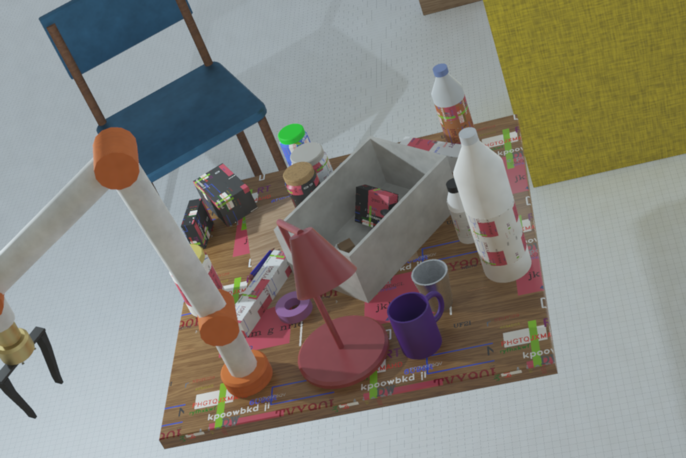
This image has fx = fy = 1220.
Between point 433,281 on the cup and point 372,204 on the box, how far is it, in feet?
Approx. 0.8 feet
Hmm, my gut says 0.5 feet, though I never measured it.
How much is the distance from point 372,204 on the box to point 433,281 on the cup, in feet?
Approx. 0.8 feet
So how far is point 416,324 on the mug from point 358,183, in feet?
Approx. 1.6 feet
